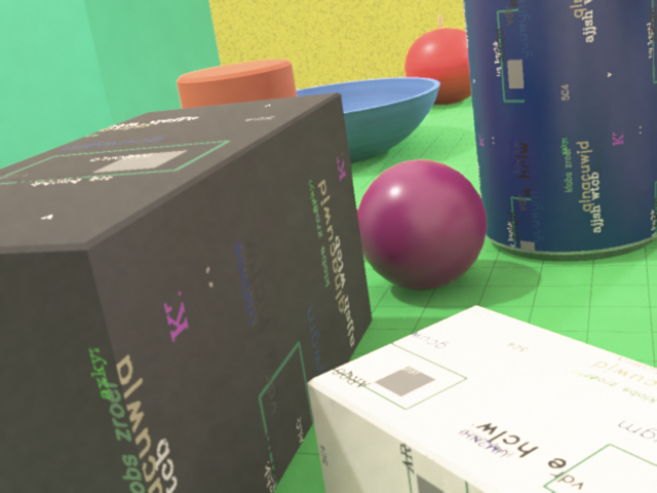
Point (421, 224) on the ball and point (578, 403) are 127 mm apart.
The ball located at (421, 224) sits 241 mm from the camera.
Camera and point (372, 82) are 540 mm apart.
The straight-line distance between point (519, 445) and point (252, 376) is 67 mm.
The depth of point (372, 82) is 540 mm.
